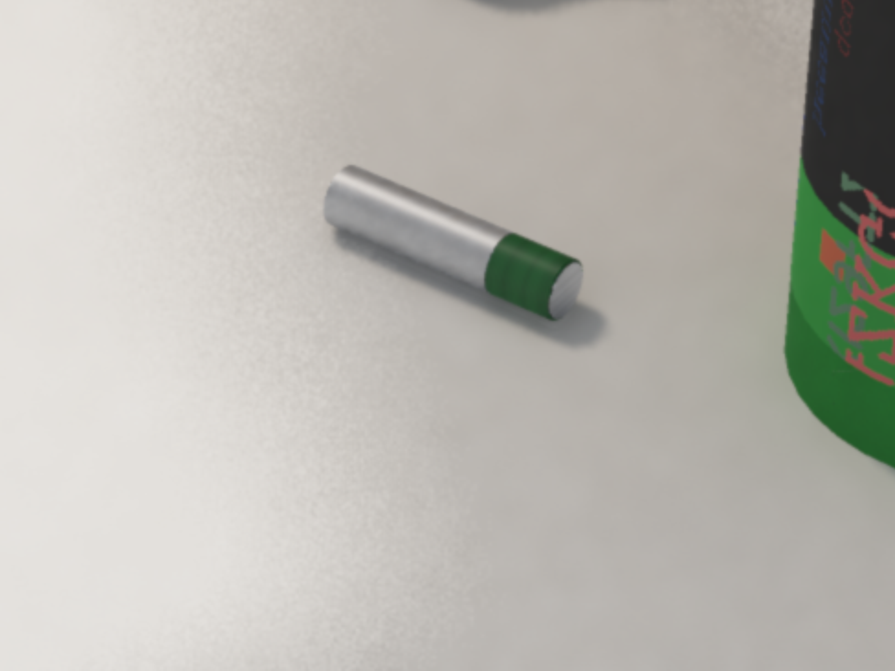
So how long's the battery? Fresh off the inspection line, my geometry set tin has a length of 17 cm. 4.5 cm.
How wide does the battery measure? 1 cm.
